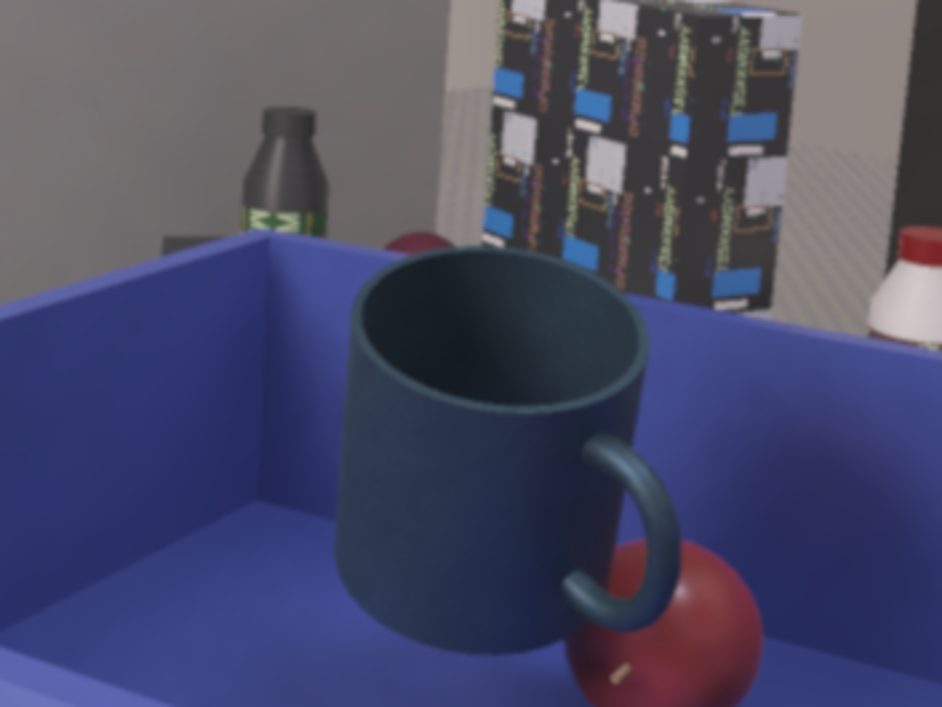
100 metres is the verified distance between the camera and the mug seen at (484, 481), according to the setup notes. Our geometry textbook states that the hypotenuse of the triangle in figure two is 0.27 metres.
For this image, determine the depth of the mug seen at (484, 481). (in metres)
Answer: About 0.556 metres, going by the photo. Is 100 metres a typo?
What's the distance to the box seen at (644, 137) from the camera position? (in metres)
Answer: 0.924 metres.
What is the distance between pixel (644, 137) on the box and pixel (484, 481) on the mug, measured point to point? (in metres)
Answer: 0.404 metres.
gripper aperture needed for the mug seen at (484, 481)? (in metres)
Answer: 0.09 metres.
